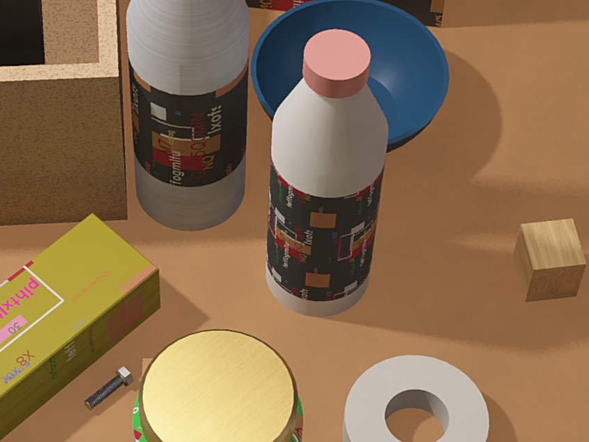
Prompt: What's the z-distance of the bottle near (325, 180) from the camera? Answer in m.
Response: approximately 0.824 metres

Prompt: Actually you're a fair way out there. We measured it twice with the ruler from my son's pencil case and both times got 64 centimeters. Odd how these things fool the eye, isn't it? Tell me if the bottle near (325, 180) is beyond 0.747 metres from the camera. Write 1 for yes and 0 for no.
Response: 0

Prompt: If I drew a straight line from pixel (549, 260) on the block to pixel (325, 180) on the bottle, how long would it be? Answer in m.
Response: approximately 0.117 metres

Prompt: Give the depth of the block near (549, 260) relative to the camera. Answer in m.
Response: approximately 0.707 metres

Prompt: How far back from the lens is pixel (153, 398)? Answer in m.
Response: approximately 0.563 metres

